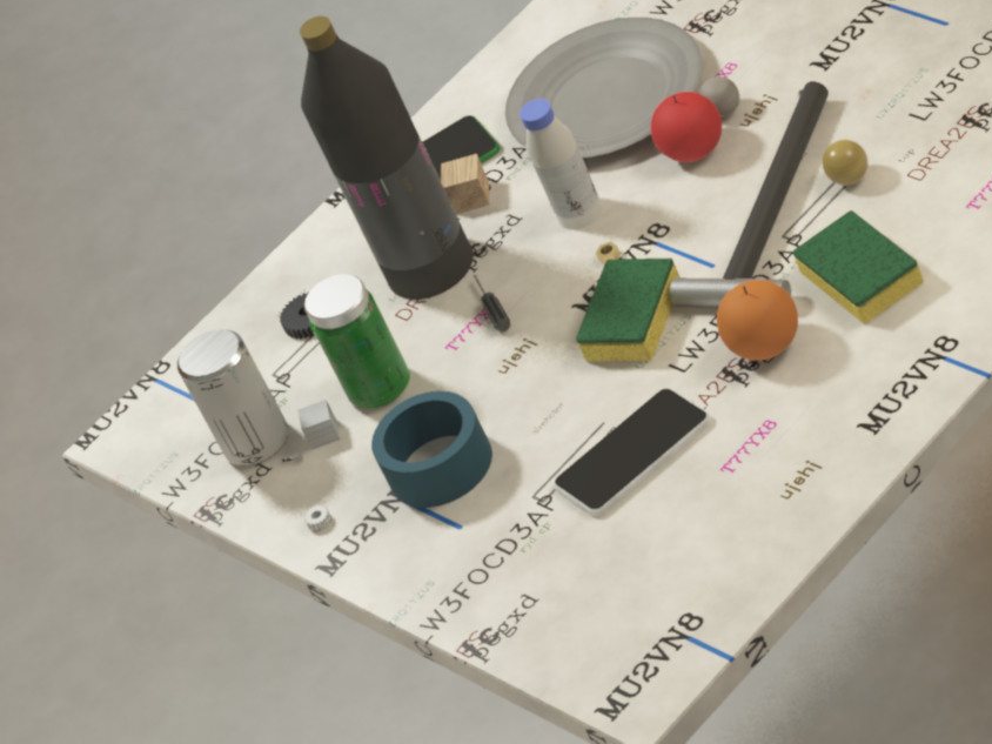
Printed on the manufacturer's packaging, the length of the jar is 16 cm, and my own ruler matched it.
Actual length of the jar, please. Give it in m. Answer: 0.16 meters
